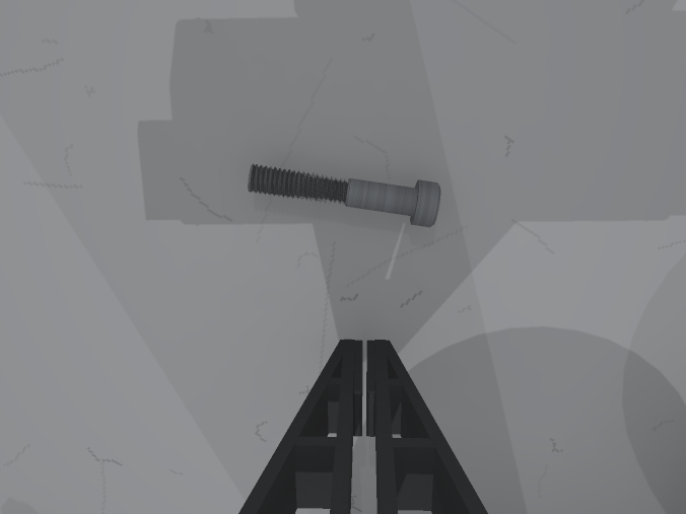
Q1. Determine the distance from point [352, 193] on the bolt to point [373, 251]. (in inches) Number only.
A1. 0.7

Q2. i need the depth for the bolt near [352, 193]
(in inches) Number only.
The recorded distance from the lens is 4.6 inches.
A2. 4.6

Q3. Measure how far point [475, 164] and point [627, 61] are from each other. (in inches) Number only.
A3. 1.4

